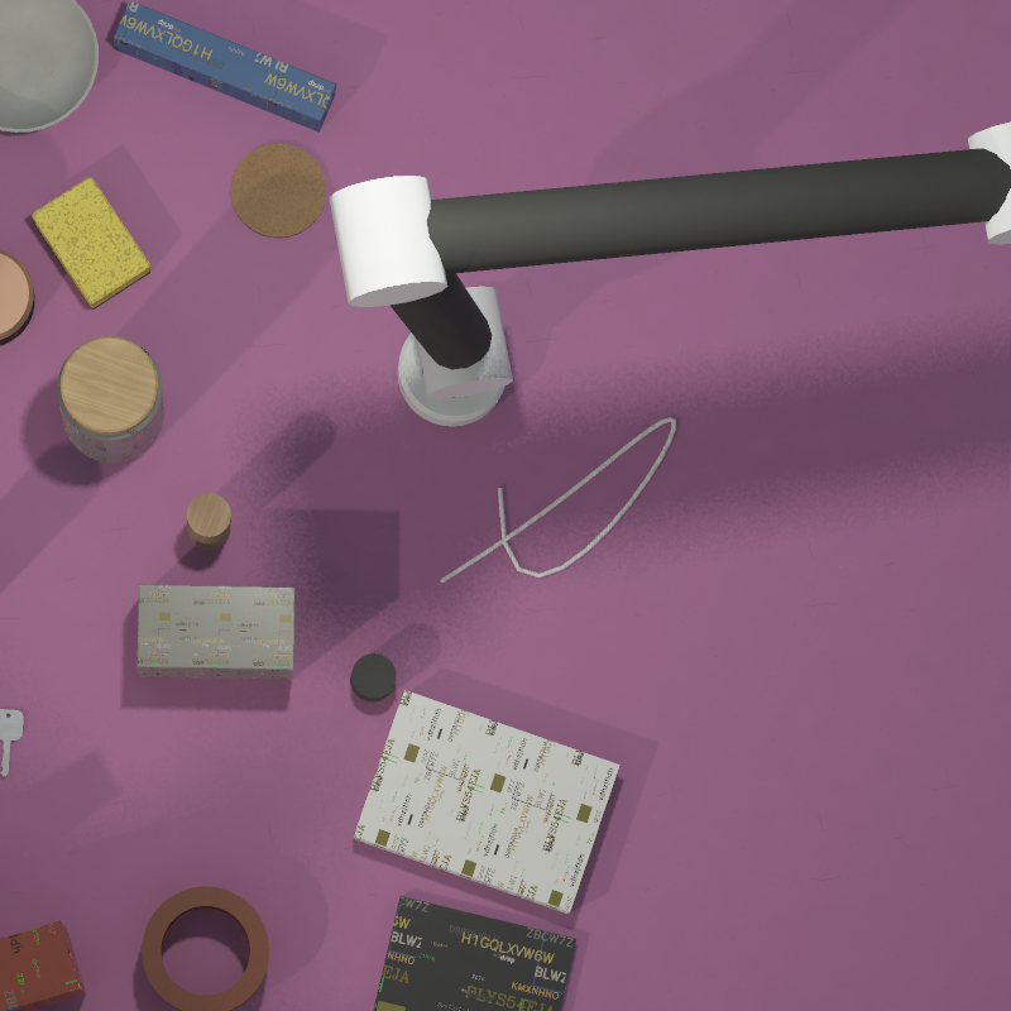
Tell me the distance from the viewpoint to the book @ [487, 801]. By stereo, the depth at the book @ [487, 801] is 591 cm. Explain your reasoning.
Distance from the camera = 591.0 cm (your figure)
Answer: 591.0 cm
